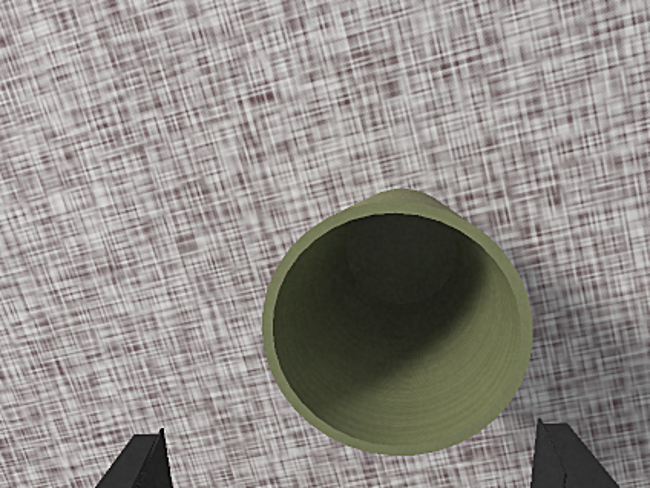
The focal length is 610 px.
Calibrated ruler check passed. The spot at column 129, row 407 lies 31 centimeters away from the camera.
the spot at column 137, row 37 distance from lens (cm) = 26.6
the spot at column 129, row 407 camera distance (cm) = 31
